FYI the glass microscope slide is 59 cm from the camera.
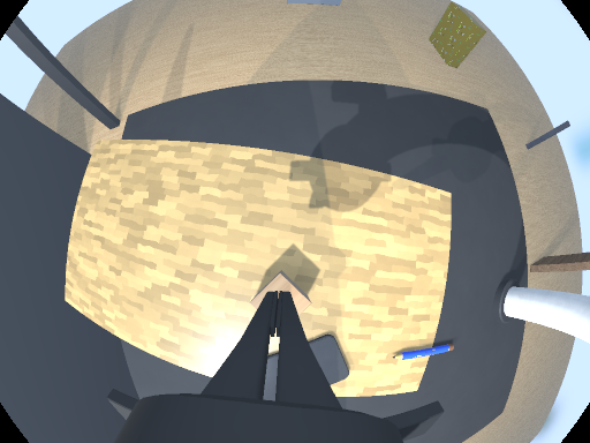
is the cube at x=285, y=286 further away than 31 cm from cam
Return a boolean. False
